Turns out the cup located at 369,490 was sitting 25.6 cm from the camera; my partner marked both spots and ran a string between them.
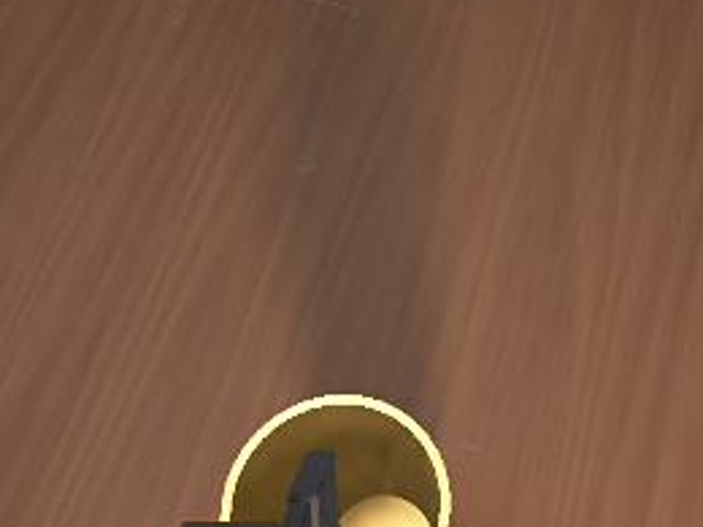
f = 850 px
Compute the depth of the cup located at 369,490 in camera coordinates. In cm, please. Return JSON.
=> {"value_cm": 25.6}
